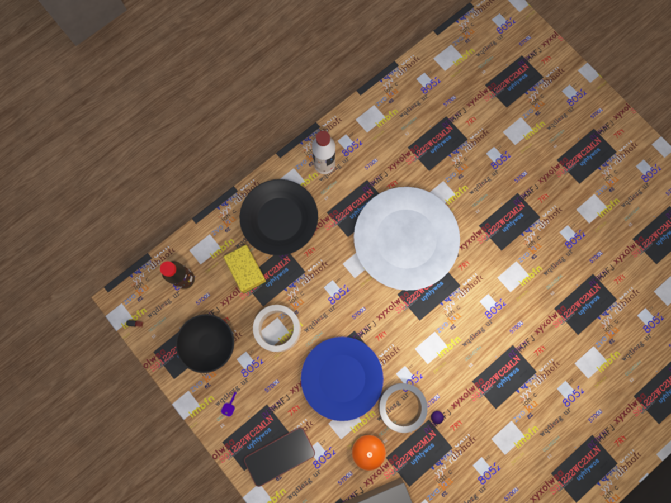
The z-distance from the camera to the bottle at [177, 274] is 1.23 m.
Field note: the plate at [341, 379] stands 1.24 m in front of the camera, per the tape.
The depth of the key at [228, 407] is 1.23 m.
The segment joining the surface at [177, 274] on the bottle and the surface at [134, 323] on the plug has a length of 0.17 m.
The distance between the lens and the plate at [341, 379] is 1.24 m.
